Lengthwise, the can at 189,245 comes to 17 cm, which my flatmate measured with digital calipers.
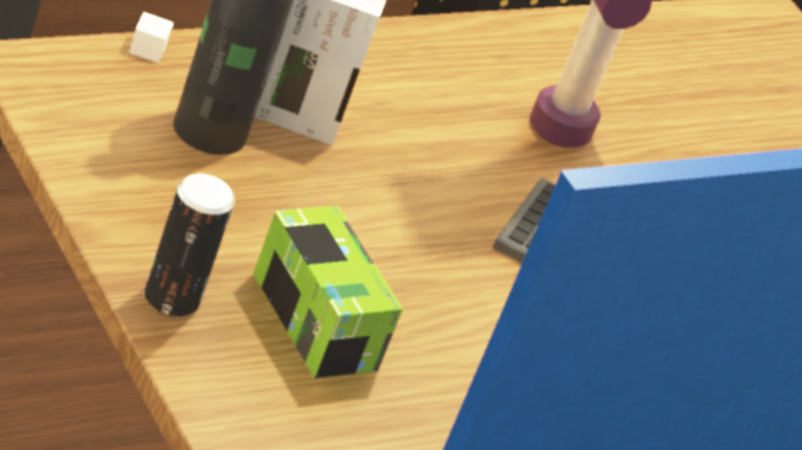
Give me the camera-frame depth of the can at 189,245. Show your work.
Actual size = 17.0 cm (from the question)
Opposite edges: (165, 315), (212, 176)
Size in pixels = √((212 - 165)² + (315 - 176)²) = 147 px
Focal length ≈ 2890 px
Distance from the camera = focal length × actual size / size in pixels = 2890 × 17.0 / 147 = 334.2 cm
